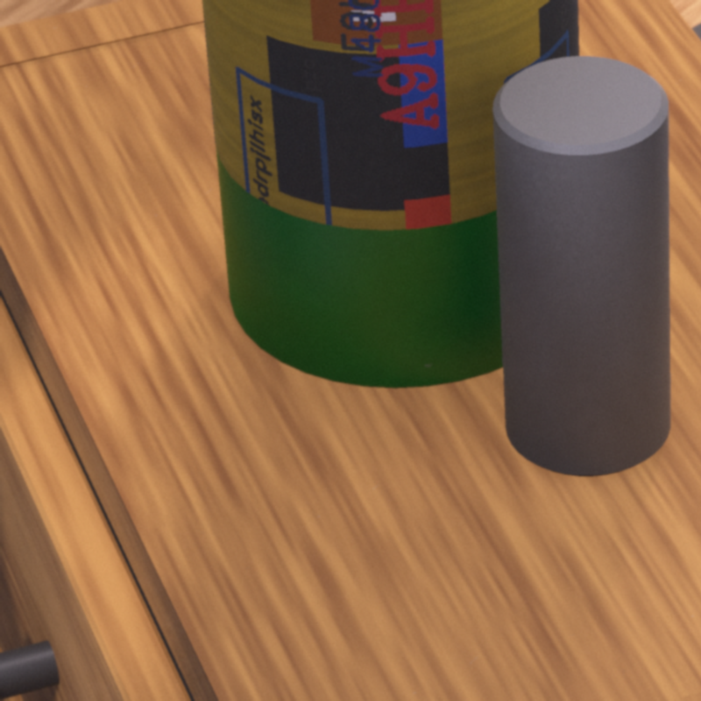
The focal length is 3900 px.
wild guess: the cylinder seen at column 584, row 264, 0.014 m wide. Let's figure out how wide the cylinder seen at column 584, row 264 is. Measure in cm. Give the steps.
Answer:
Depth ≈ 75.9 cm
Edge pixels: (499, 268), (668, 264)
Size in pixels = sqrt((668 - 499)^2 + (268 - 264)^2) = 169 px
Physical size = depth * size in pixels / focal length = 75.9 * 169 / 3900 = 3.3 cm
